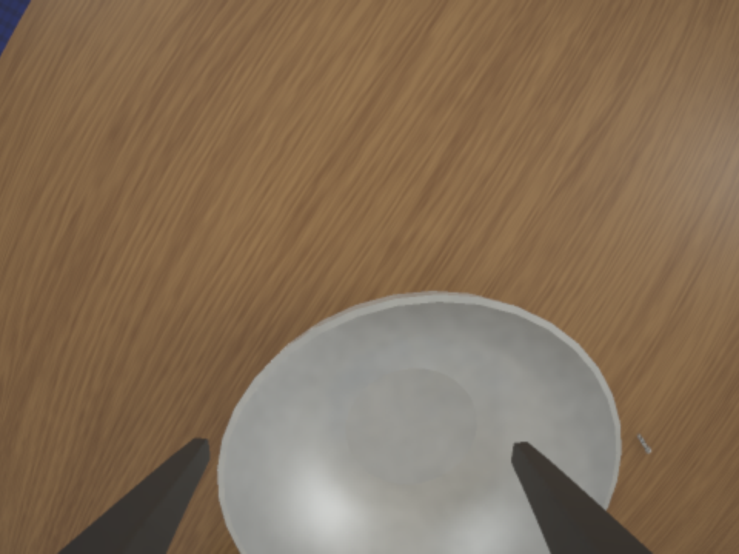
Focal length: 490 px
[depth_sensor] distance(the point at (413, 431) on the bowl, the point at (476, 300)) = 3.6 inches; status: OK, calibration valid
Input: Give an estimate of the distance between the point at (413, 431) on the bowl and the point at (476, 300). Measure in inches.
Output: 3.6 inches
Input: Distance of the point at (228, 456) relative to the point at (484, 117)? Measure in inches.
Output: 6.4 inches
